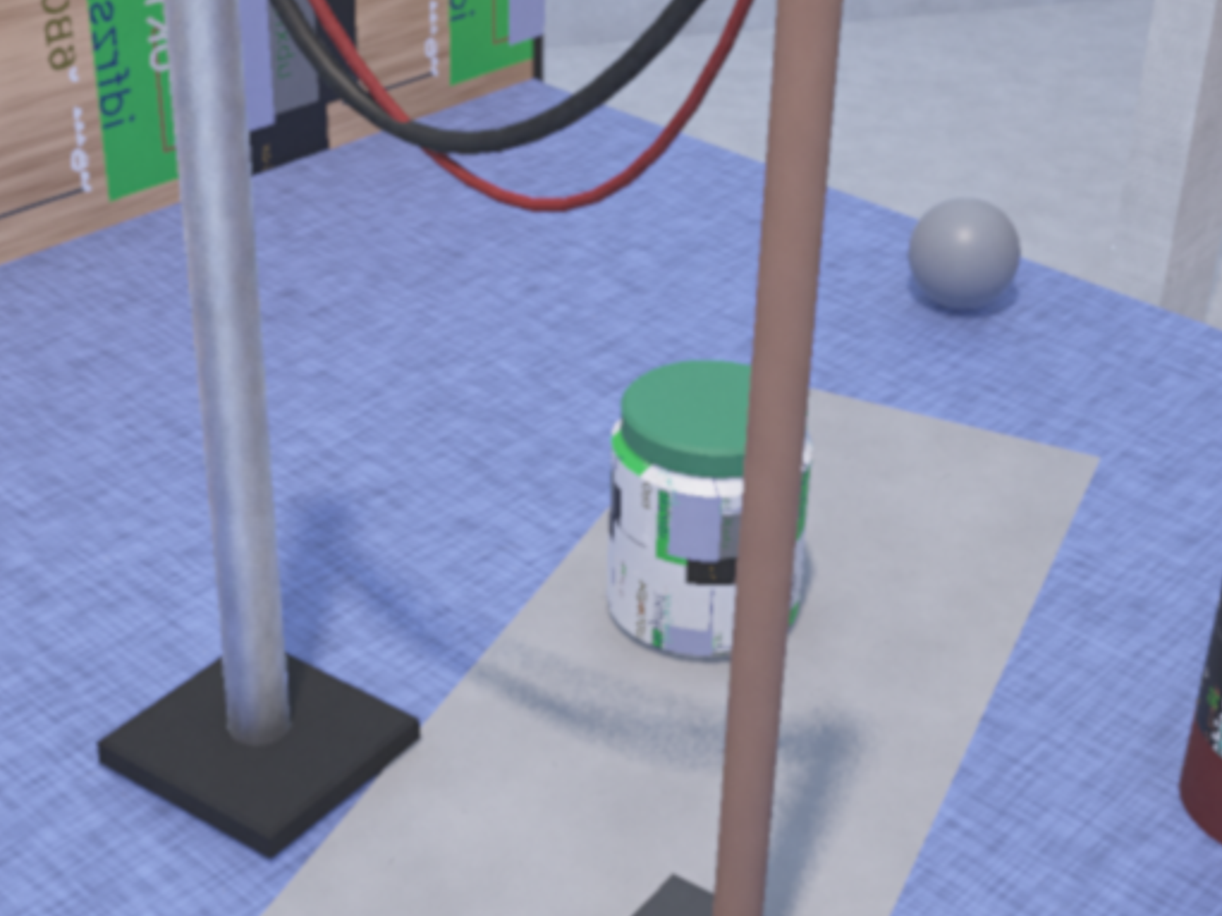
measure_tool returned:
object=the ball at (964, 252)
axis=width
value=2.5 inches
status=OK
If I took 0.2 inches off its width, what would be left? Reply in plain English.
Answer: That would be 2.3 inches.
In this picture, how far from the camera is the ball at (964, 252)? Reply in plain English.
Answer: The ball at (964, 252) sits 44.7 inches from the camera.
